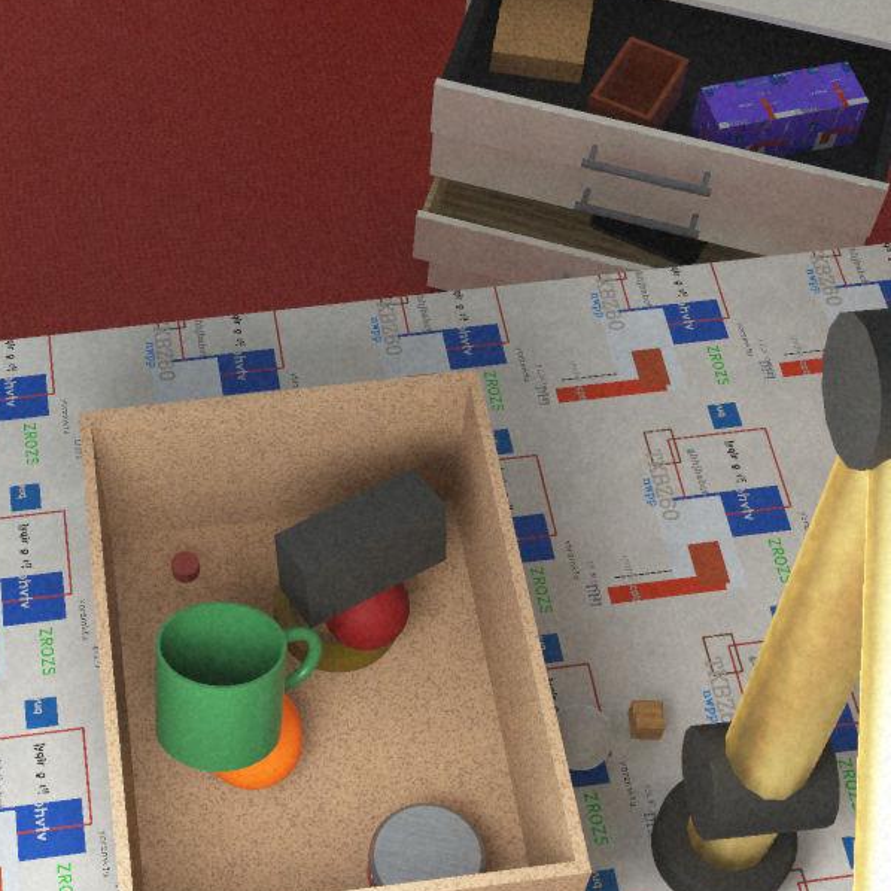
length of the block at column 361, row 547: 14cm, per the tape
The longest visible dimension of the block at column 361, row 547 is 14cm.
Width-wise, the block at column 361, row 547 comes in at 8cm.
